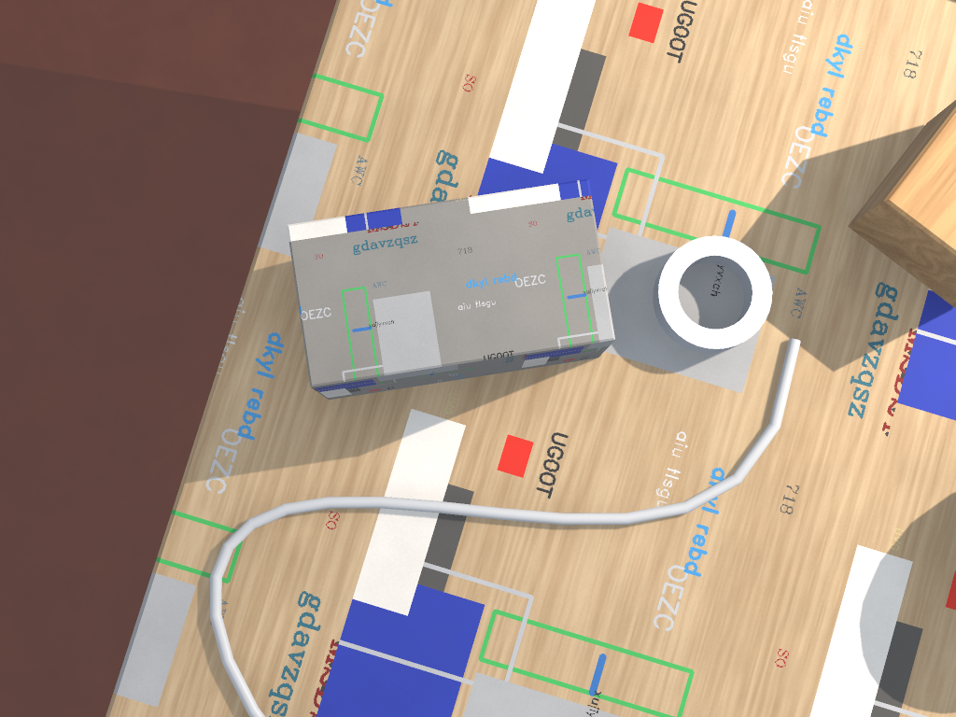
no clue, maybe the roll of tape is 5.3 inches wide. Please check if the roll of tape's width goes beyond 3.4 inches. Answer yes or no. no
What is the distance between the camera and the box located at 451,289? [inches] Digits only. 22.6
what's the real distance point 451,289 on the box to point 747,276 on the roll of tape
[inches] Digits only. 5.6
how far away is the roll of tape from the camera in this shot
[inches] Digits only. 25.1
